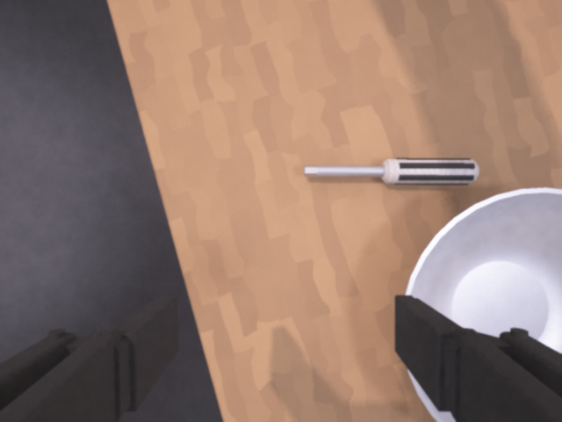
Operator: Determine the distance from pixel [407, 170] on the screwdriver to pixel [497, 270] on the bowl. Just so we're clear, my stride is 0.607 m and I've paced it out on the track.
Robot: Approx. 0.11 m
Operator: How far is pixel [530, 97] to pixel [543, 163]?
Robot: Approx. 0.054 m
